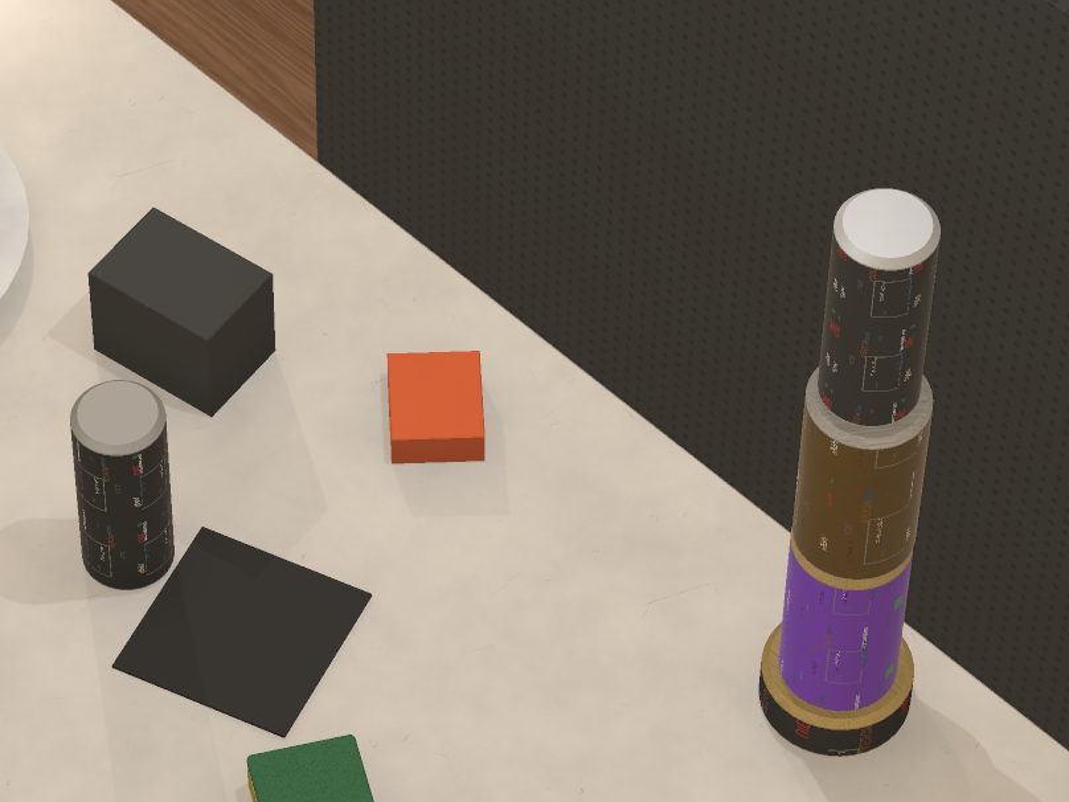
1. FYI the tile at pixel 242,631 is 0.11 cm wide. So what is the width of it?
Roughly 0.11 m. The 0.11 cm figure must have the wrong number or unit.
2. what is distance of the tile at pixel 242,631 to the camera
2.78 m
